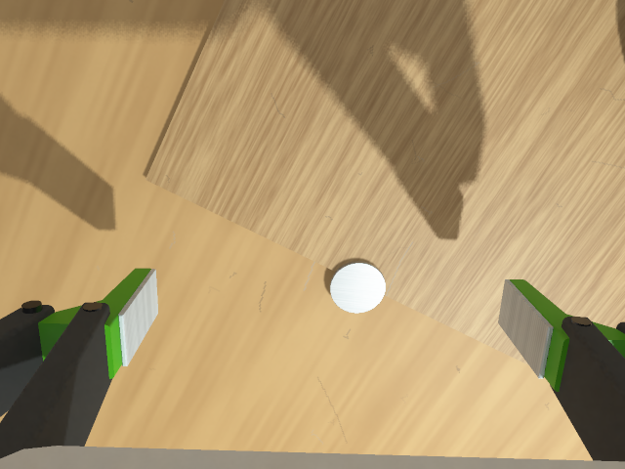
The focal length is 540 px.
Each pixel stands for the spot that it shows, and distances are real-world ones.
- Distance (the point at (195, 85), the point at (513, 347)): 15.2 cm
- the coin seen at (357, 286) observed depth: 19.6 cm
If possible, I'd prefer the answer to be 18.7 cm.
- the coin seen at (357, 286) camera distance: 19.6 cm
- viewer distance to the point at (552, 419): 22.4 cm
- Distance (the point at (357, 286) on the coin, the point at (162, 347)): 7.9 cm
